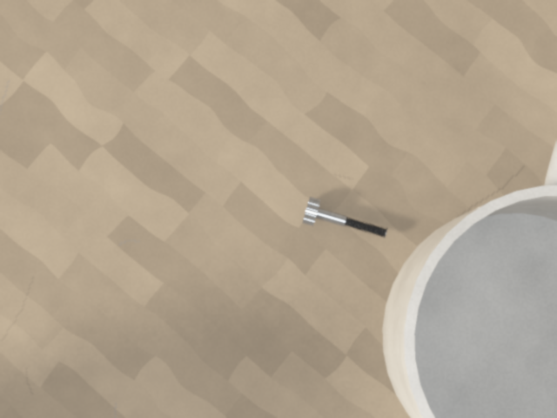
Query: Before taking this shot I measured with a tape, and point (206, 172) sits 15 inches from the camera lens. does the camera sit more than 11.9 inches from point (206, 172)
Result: yes
